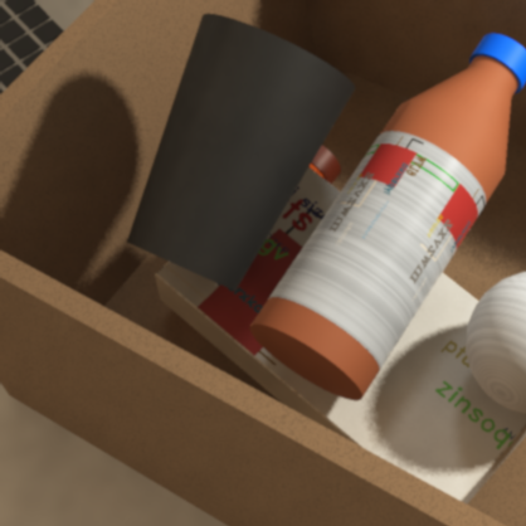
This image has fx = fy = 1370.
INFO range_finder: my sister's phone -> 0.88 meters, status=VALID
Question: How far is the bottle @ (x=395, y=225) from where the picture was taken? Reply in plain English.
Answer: 0.619 meters from the camera.

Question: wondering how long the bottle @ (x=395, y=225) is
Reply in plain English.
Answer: About 0.193 meters, I think.

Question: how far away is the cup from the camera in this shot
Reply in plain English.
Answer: The depth is 0.617 meters.

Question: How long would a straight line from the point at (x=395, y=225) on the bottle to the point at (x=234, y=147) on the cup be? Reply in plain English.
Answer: That's roughly 0.081 meters.

